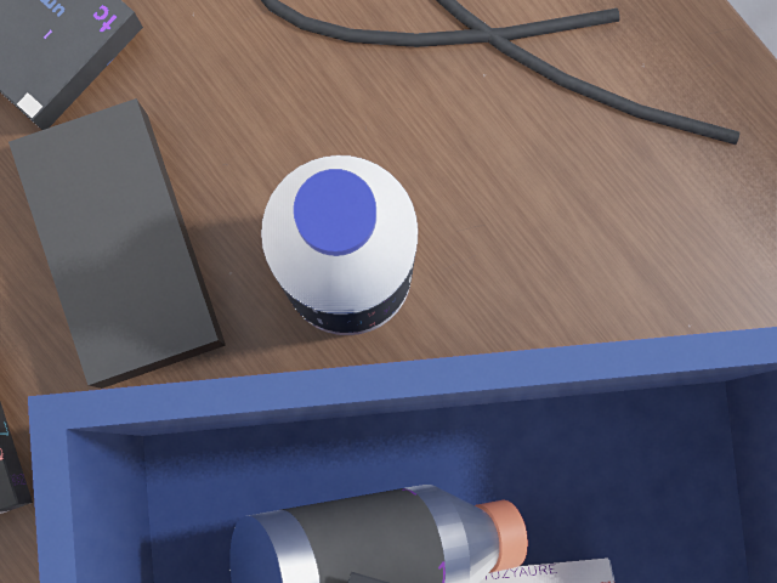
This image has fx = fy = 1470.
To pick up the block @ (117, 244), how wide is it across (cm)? 6.4 centimetres.
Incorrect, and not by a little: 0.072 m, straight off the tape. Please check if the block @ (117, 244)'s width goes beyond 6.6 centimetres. Yes.
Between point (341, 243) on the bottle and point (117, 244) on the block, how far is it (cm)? 20.1 centimetres.
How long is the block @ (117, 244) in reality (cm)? 13.6 centimetres.
